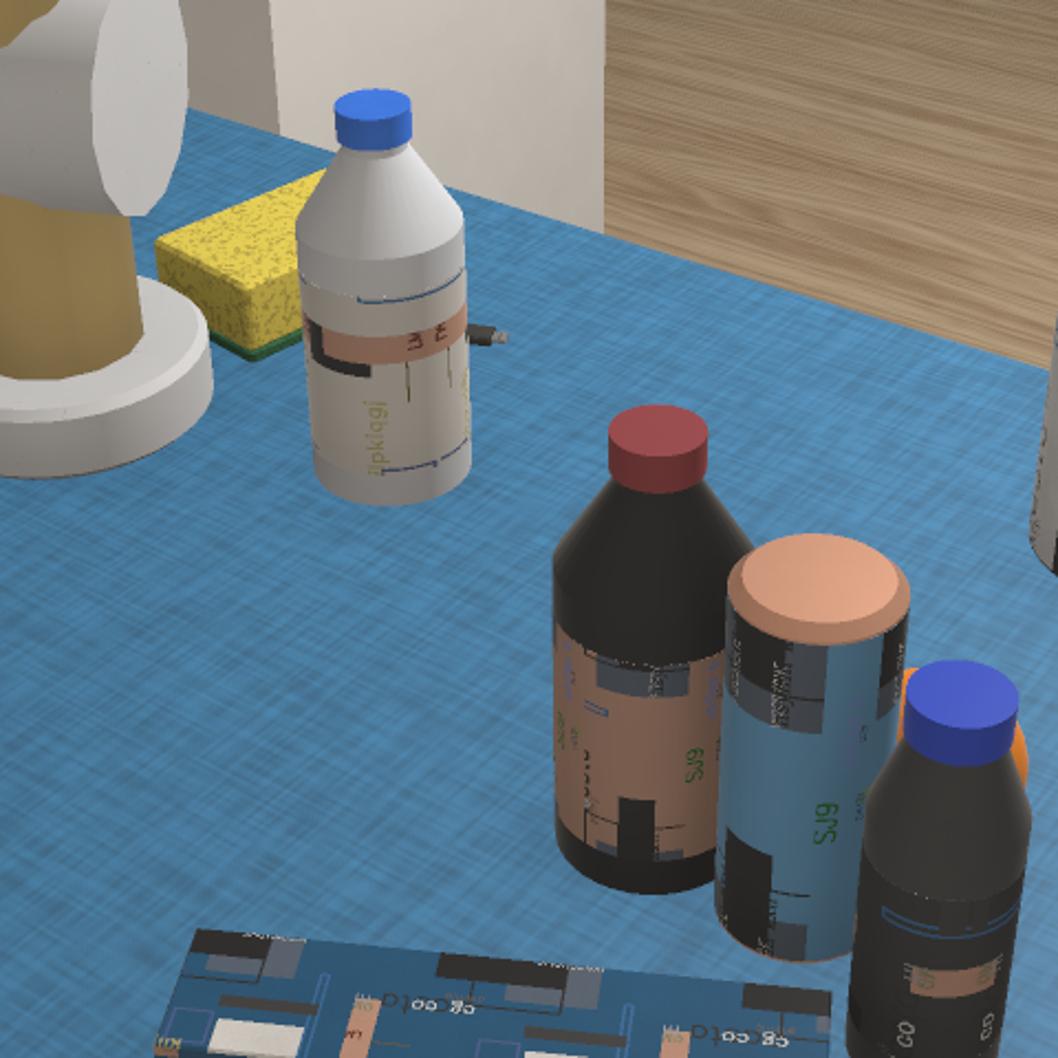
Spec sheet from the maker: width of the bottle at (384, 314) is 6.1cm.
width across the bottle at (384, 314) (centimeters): 6.1
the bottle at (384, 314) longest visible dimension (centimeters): 15.8
